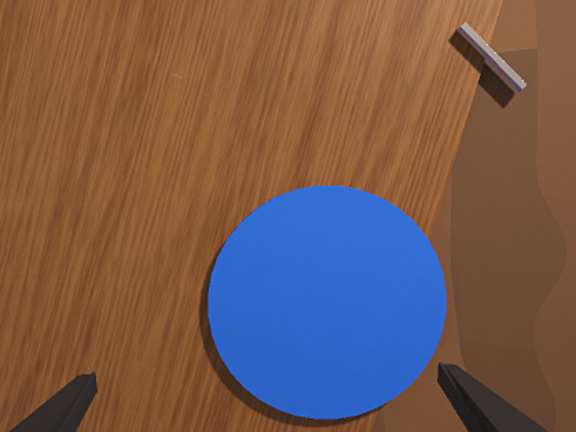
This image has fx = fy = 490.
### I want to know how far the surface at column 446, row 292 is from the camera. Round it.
21 centimeters.

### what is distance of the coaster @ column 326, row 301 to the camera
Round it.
21 centimeters.

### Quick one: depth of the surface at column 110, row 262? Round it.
20 centimeters.

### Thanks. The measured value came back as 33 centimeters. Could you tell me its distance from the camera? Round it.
33 centimeters.

